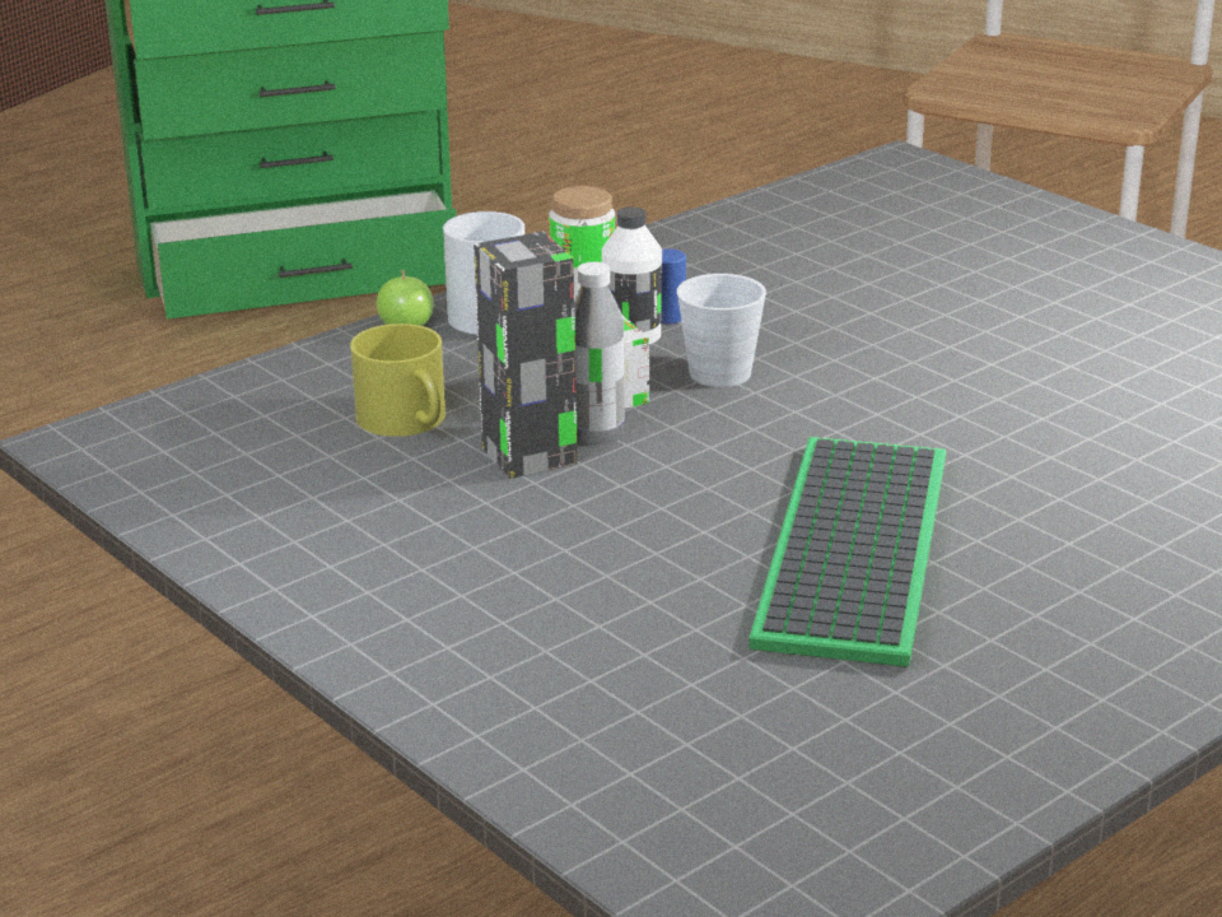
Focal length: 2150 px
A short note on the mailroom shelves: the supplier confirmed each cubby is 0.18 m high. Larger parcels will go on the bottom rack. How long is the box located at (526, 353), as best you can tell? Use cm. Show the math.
Distance: about 199.3 cm
Edges: (522, 235), (532, 473)
Size in the image = sqrt((532 - 522)^2 + (473 - 235)^2) = 238 px
Actual size = distance * size in the image / focal length = 199.3 * 238 / 2150 = 22.1 cm
